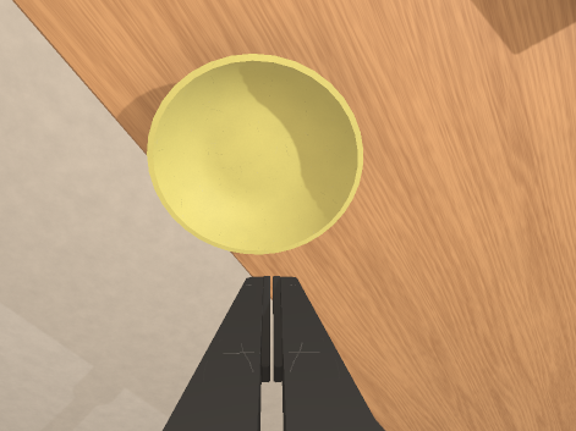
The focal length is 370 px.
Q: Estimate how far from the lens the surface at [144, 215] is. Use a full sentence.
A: The depth of the surface at [144, 215] is 128.1 cm.
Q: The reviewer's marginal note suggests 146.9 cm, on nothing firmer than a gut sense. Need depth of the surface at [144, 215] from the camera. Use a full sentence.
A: Along the camera's viewing axis, the surface at [144, 215] is 128.1 cm out.
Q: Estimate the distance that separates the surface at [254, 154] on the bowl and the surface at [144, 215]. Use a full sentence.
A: The vector from the surface at [254, 154] on the bowl to the surface at [144, 215] has a length of 116.9 cm.
